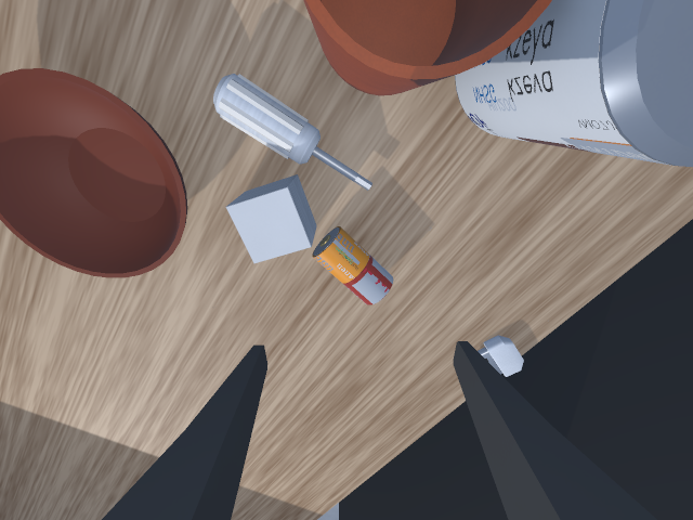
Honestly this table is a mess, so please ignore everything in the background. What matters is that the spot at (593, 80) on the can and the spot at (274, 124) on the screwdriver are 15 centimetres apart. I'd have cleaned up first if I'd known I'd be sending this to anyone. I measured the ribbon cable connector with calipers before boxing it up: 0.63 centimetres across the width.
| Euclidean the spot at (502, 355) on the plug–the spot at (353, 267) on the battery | 17 centimetres. |
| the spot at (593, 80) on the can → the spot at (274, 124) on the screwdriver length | 15 centimetres. |
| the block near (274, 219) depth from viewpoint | 19 centimetres. |
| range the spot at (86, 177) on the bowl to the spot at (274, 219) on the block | 15 centimetres. |
